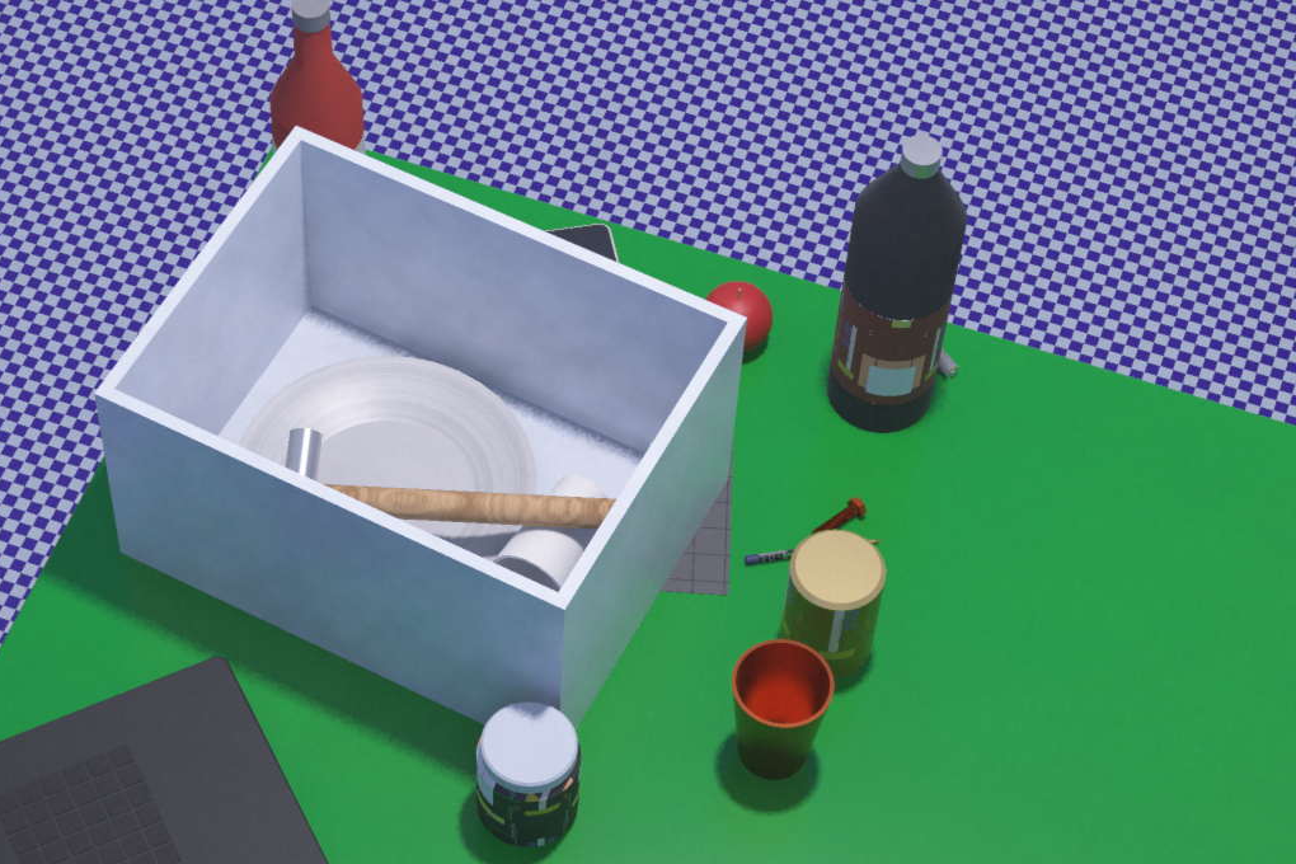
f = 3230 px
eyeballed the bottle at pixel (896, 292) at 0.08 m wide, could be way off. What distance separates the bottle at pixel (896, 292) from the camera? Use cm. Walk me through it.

Physical span ≈ 8.7 cm
Edge pixels: (844, 272), (952, 294)
Apparent span = √((952 − 844)² + (294 − 272)²) = 110 px
Depth = focal length × physical span ÷ apparent span = 3230 × 8.7 ÷ 110 = 255.5 cm
